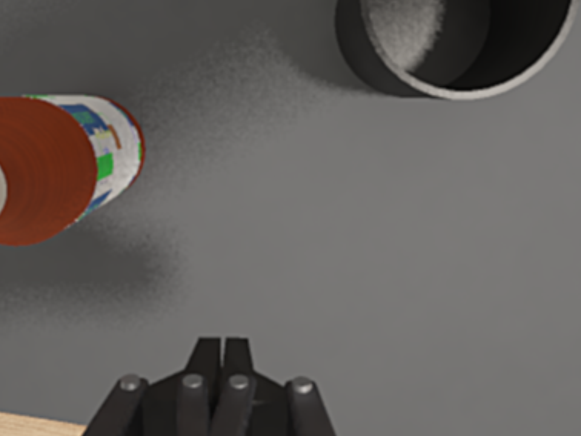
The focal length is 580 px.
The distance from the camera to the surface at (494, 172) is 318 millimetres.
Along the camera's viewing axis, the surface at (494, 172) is 318 millimetres out.
